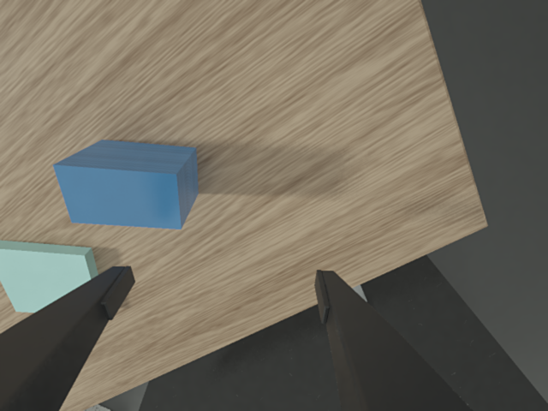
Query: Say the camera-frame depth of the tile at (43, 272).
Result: 18.7 cm
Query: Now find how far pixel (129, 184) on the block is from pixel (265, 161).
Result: 7.5 cm
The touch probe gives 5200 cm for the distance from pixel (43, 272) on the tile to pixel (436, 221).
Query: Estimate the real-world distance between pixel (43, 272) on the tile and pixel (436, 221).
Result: It looks closer to 28 cm, so I'd double-check that 5200 cm.
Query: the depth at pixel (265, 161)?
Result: 16 cm
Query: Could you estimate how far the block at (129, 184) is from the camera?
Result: 12.1 cm
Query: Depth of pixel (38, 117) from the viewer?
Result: 14.4 cm
